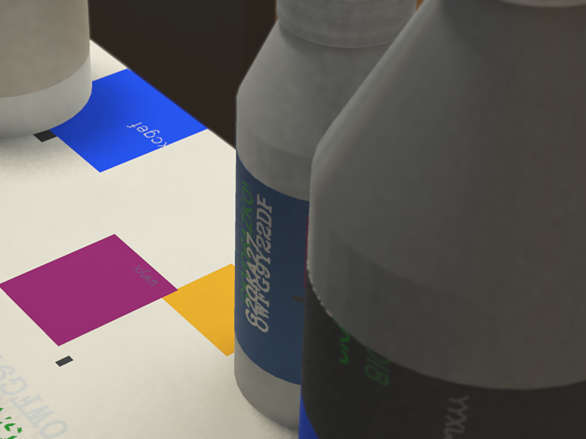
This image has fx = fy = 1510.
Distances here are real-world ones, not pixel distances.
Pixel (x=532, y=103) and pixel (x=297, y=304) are 13.9 centimetres apart.
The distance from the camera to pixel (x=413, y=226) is 22.5 centimetres.
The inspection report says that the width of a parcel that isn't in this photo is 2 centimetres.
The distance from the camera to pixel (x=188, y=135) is 47.3 centimetres.
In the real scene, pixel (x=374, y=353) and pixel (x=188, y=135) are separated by 24.3 centimetres, point to point.
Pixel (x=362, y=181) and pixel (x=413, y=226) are 1.2 centimetres apart.
